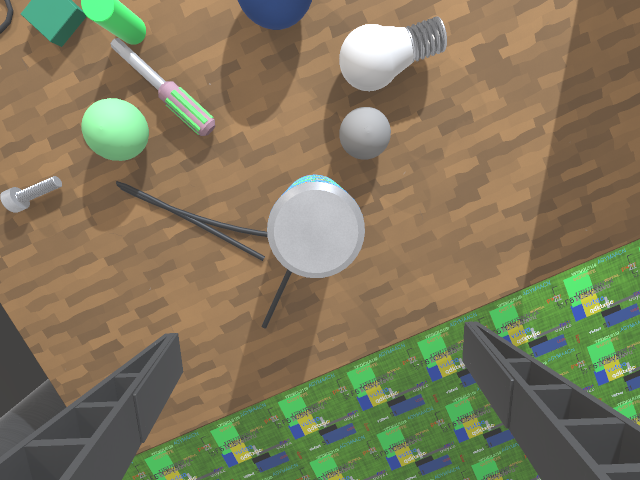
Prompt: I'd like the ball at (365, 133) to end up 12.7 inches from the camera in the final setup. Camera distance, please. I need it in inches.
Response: It's roughly 11.9 inches from the lens.

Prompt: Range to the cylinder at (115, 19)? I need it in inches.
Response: It's about 11 inches away.

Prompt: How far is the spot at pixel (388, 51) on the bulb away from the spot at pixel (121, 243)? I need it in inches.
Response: About 10.4 inches, straight-line.

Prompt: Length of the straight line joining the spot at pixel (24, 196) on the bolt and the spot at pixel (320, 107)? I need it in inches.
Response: Somewhere around 9.8 inches.

